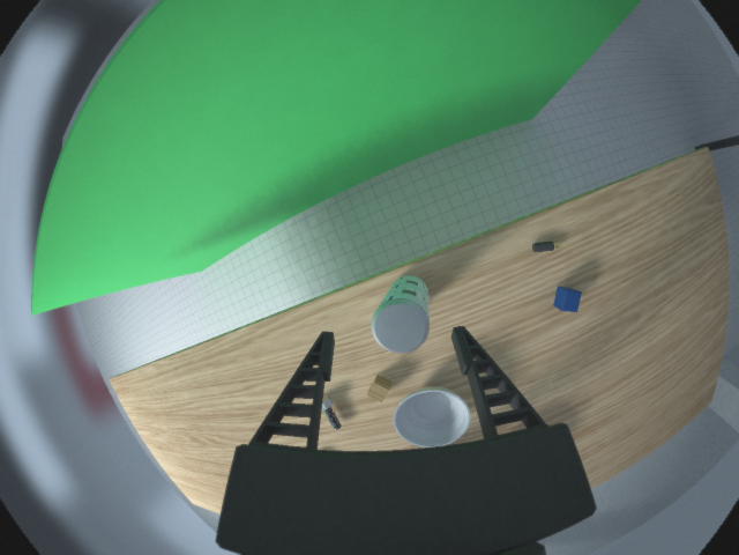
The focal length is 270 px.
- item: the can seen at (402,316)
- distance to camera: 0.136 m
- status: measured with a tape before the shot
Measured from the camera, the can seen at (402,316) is 0.136 m away.
